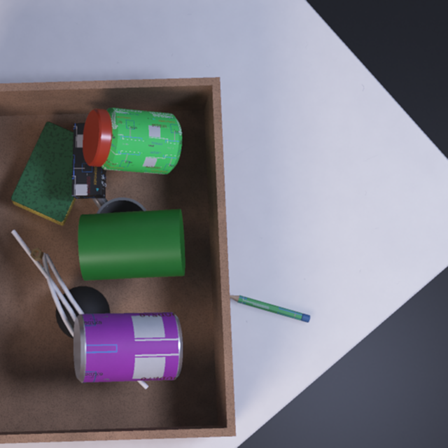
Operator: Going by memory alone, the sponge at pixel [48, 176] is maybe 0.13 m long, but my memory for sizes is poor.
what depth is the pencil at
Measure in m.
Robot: The depth of the pencil is 1.4 m.
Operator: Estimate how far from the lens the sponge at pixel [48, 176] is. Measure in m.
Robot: The depth of the sponge at pixel [48, 176] is 1.39 m.
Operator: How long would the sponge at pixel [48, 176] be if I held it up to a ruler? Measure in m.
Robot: The longest visible dimension of the sponge at pixel [48, 176] is 0.11 m.
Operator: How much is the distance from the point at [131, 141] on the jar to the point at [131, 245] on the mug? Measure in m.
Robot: The Euclidean distance from the point at [131, 141] on the jar to the point at [131, 245] on the mug measures 0.11 m.
